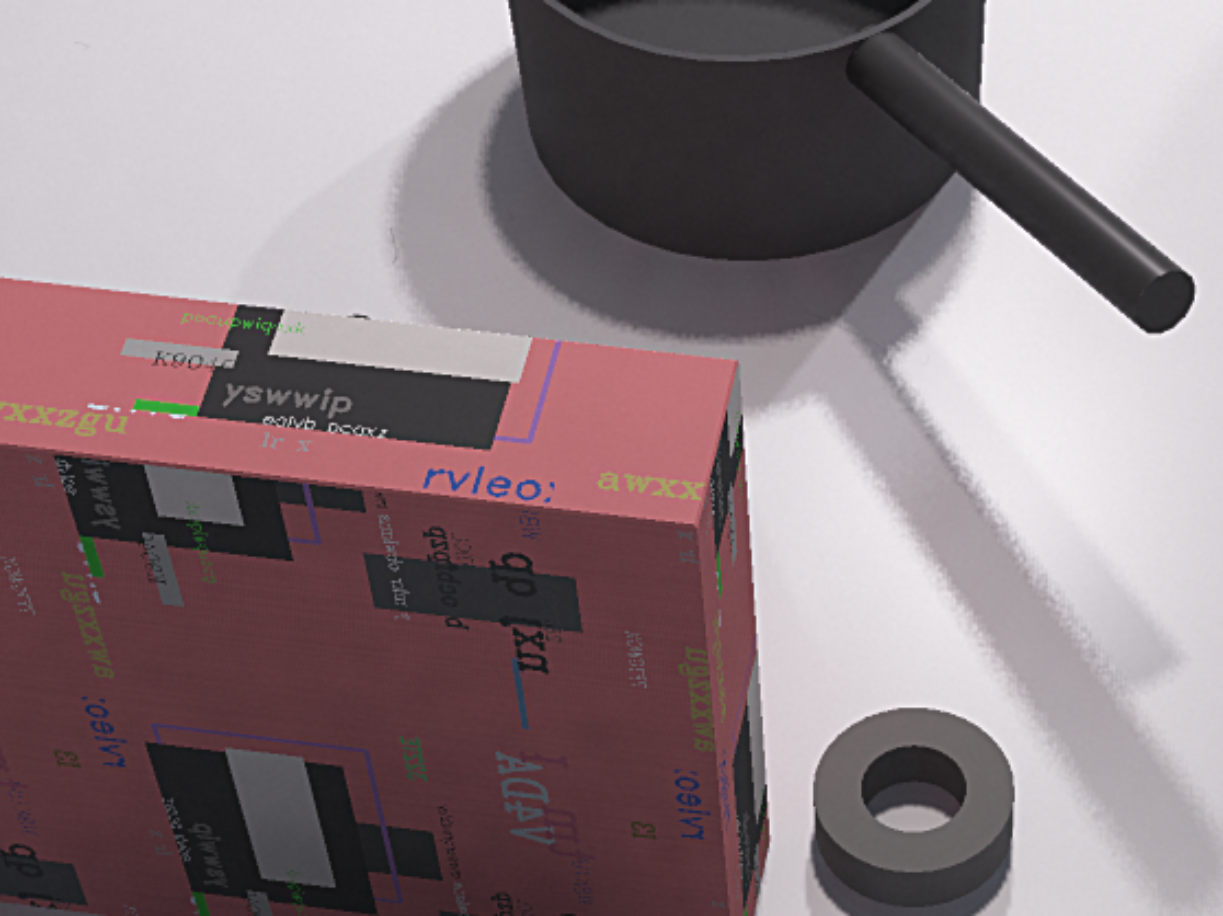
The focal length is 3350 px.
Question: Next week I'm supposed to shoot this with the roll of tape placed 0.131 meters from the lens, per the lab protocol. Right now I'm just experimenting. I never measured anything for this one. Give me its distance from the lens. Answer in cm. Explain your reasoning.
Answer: Physical size ≈ 6.0 cm
Edges: (814, 807), (1013, 807)
Size in the image = 1013 - 814 = 199 px
Depth = focal length · physical size / size in the image = 3350 · 6.0 / 199 = 101.0 cm
